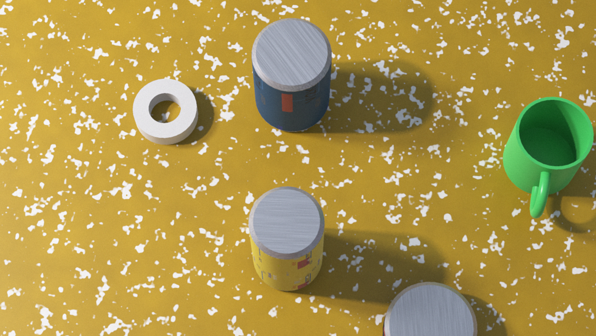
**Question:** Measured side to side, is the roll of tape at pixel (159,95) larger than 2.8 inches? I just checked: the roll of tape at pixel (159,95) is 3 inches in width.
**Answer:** yep

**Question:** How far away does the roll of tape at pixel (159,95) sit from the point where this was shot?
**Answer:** 57.9 inches

